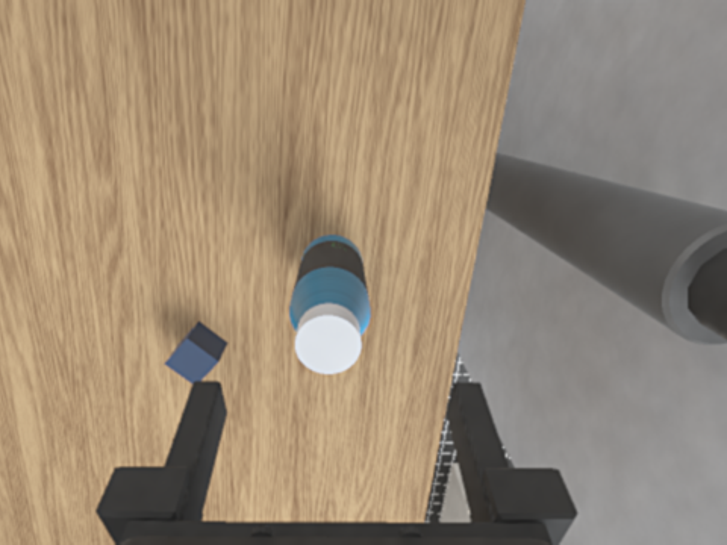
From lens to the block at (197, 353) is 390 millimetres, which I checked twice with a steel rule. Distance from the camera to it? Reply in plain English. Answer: The distance from the camera to the block at (197, 353) is 390 millimetres.
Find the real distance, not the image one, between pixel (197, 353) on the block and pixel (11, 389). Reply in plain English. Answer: Going straight from pixel (197, 353) on the block to pixel (11, 389) covers 224 millimetres.
